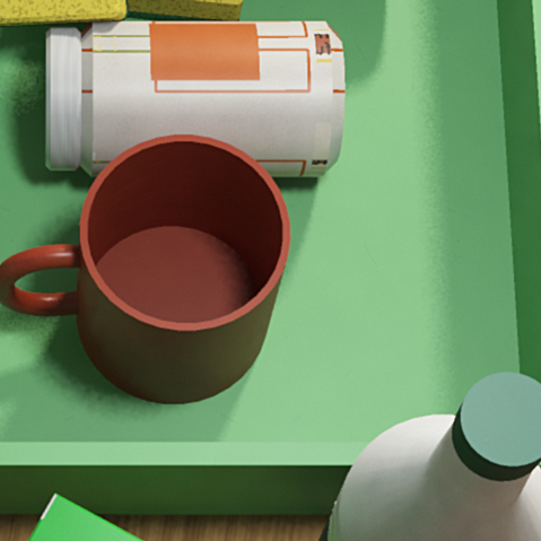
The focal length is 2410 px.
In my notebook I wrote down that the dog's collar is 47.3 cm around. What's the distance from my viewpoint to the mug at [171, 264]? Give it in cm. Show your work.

True size ≈ 9.7 cm
Edge pixels: (85, 201), (266, 331)
Size in the image = √((266 - 85)² + (331 - 201)²) = 223 px
Distance = focal length · true size / size in the image = 2410 · 9.7 / 223 = 104.8 cm
